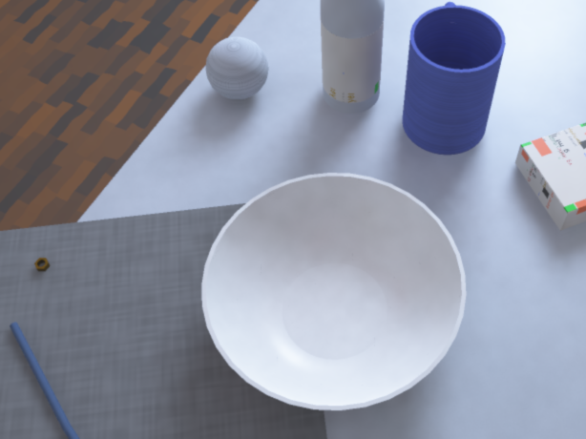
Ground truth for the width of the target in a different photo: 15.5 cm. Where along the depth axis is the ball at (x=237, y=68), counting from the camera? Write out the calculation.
Actual size ≈ 5.5 cm
Edges: (205, 68), (267, 68)
Size in pixels = 267 - 205 = 62 px
Focal length ≈ 780 px
Distance = focal length · actual size / size in pixels = 780 · 5.5 / 62 = 69.2 cm
